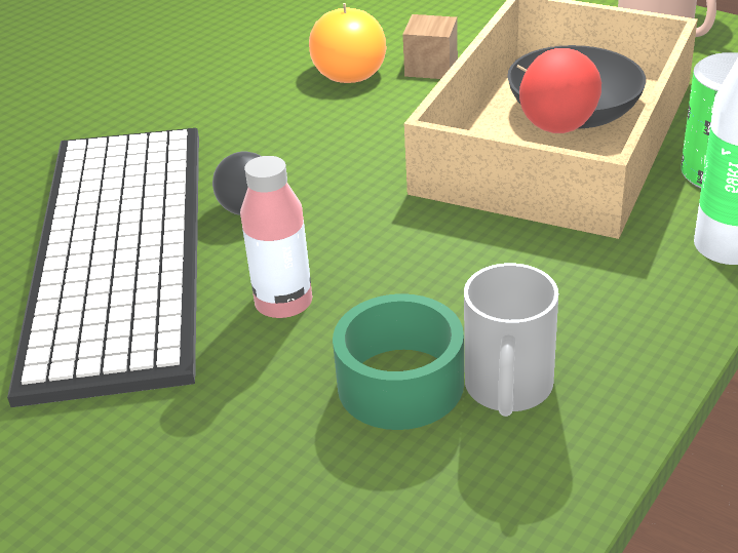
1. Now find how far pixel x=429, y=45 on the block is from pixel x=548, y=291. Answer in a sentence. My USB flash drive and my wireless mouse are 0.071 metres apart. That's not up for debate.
A string stretched from pixel x=429, y=45 on the block to pixel x=548, y=291 would measure 0.471 metres.
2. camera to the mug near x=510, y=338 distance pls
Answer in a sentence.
Seen from the camera, the mug near x=510, y=338 lies at a depth of 0.742 metres.
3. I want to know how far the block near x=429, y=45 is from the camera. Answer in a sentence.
Seen from the camera, the block near x=429, y=45 lies at a depth of 1.168 metres.
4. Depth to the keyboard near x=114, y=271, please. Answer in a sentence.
The distance from the camera to the keyboard near x=114, y=271 is 0.922 metres.
